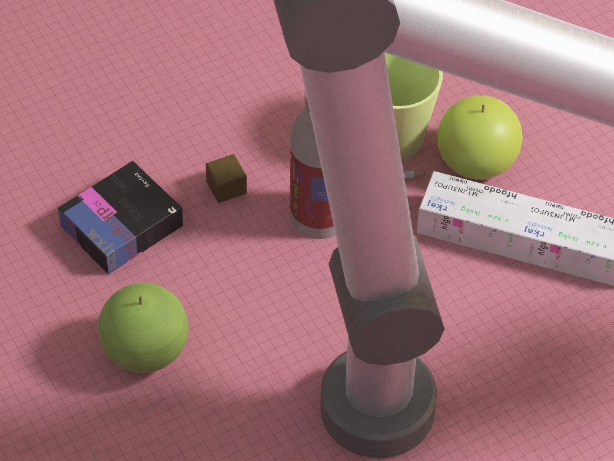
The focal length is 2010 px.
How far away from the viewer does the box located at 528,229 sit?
approx. 1.77 meters

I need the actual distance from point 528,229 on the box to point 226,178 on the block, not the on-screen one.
approx. 0.27 meters

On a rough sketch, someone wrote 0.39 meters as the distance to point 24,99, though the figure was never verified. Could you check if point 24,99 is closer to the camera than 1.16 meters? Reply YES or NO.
NO

